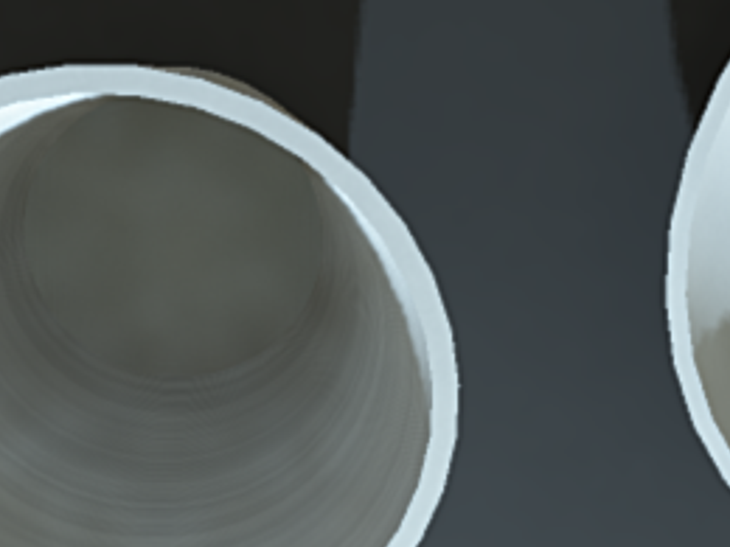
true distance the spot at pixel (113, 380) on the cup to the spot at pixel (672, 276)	9.3 centimeters
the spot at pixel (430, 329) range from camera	15.5 centimeters
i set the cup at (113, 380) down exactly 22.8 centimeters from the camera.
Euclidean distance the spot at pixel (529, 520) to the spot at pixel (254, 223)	7.6 centimeters
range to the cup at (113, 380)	22.8 centimeters
